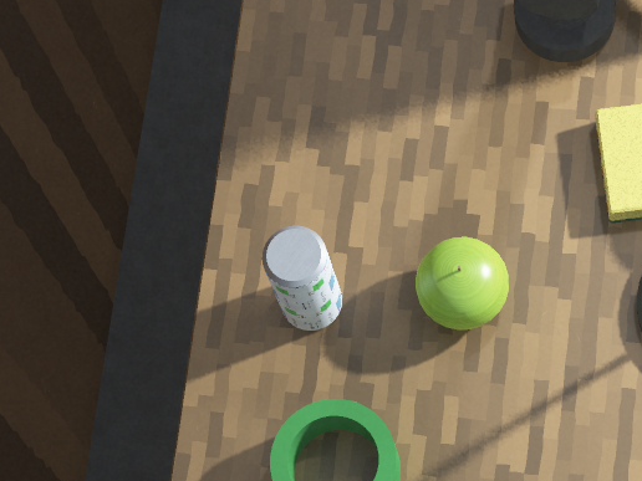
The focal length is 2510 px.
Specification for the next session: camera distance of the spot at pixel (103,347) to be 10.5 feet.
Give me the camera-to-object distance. The camera is separated from the spot at pixel (103,347) by 10.1 feet.
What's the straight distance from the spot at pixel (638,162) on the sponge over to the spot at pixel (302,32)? The direct distance between the spot at pixel (638,162) on the sponge and the spot at pixel (302,32) works out to 1.1 feet.
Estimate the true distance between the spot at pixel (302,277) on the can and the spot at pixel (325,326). The vector from the spot at pixel (302,277) on the can to the spot at pixel (325,326) has a length of 0.4 feet.
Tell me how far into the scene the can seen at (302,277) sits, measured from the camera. The depth of the can seen at (302,277) is 6.7 feet.
